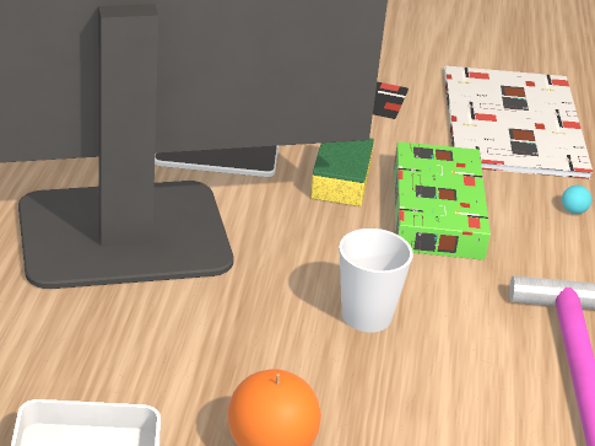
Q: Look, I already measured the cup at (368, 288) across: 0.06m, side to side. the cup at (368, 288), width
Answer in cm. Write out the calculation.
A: True size ~ 6.0 cm, as given
Answer: 6.0 cm
